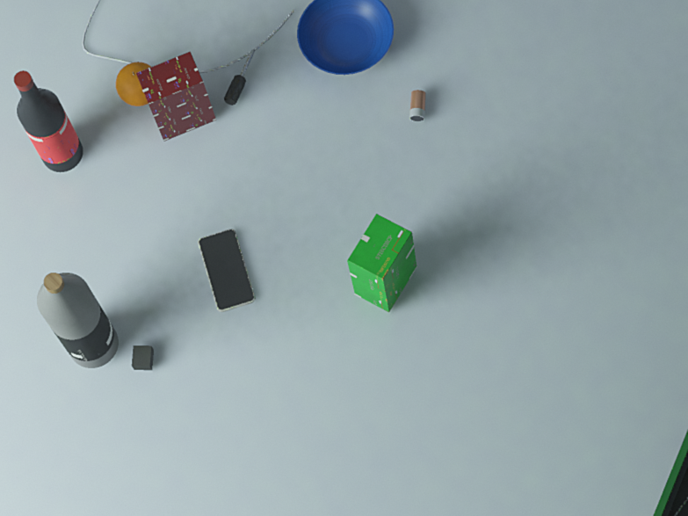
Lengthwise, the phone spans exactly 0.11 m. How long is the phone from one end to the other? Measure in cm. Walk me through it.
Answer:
True size ≈ 11.0 cm, as given
There's nothing to calculate: the length is 11.0 cm.
